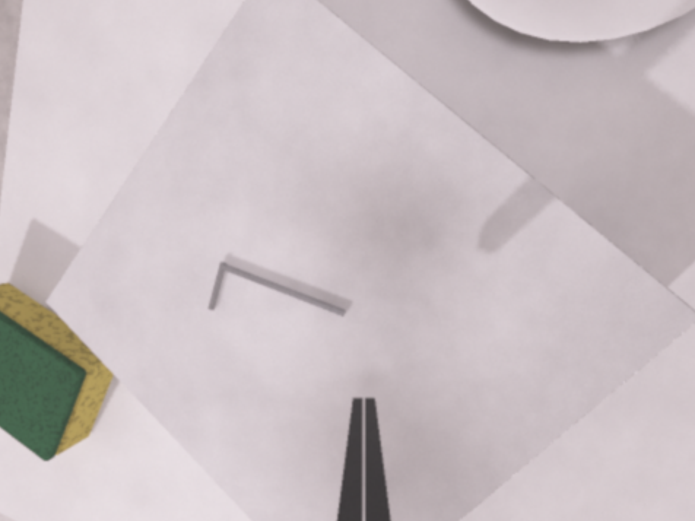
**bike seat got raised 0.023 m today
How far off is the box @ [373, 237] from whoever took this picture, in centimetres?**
19 cm

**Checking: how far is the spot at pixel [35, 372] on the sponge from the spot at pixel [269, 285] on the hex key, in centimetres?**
18.3 cm

